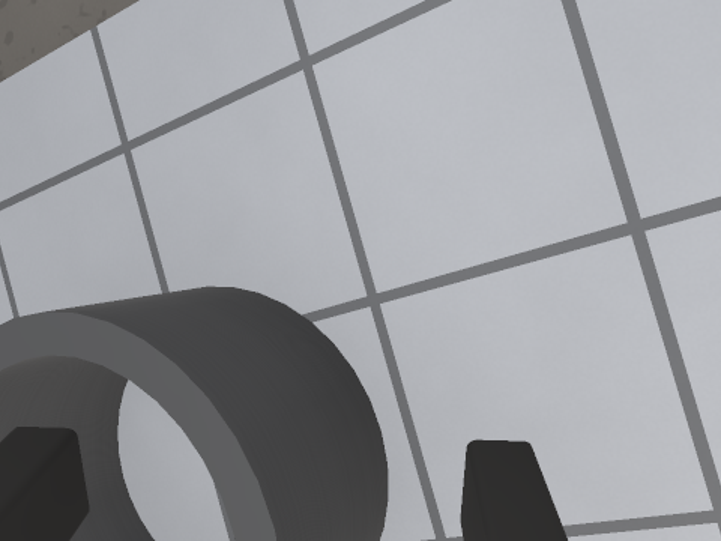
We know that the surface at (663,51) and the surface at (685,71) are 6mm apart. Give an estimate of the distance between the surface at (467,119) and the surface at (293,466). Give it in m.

0.084

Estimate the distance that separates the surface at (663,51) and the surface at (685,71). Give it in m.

0.006

